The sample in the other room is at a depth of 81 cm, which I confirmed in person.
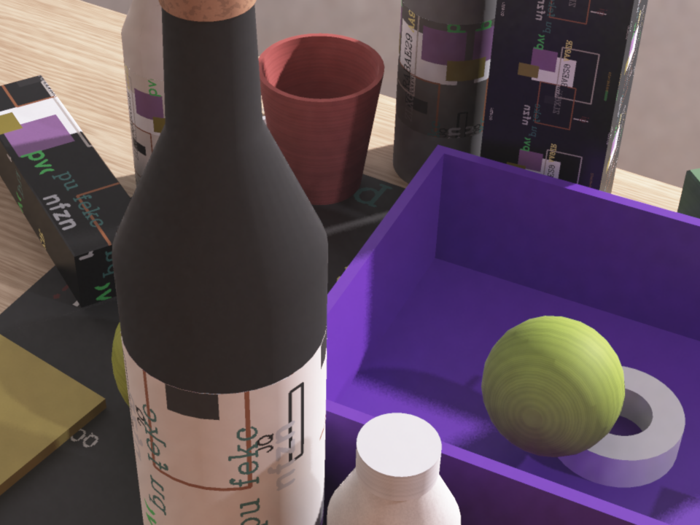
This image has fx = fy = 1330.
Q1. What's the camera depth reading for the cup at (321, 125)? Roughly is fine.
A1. Close to 74 cm.

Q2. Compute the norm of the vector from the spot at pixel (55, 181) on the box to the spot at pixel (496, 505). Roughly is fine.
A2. ~33 cm

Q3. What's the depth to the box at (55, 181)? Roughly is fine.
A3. The camera is 74 cm from the box at (55, 181).

